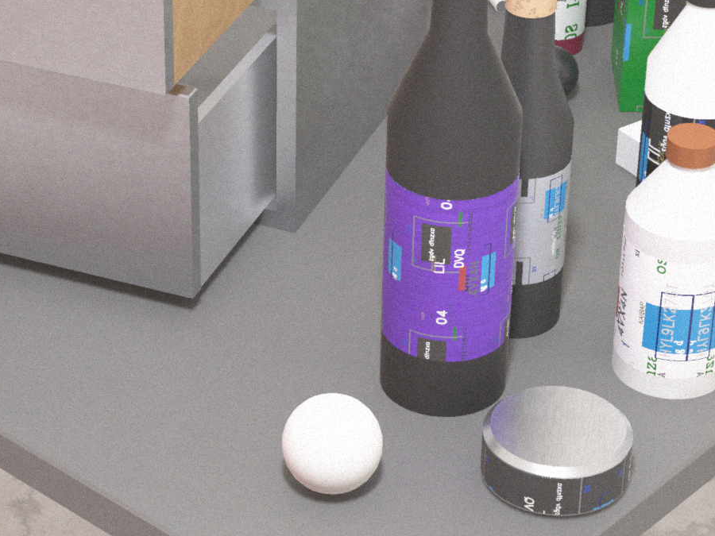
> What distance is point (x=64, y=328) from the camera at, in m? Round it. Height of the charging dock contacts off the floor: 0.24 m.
The camera is 1.6 m from point (x=64, y=328).
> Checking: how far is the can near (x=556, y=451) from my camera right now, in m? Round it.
1.4 m or so.
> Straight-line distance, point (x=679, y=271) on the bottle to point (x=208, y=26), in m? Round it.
Roughly 0.3 m in a straight line.
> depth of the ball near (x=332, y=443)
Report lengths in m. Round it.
I'd estimate 1.4 m.
